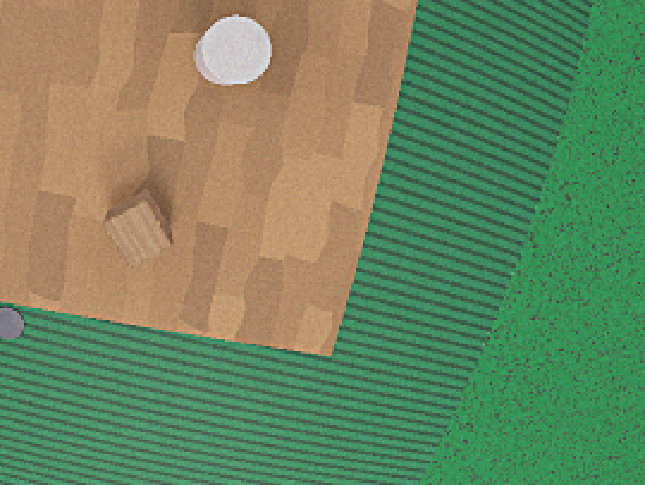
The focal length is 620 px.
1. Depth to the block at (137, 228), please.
approximately 0.354 m
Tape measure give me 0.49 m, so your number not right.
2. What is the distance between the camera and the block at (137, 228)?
0.49 m
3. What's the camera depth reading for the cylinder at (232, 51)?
approximately 0.437 m
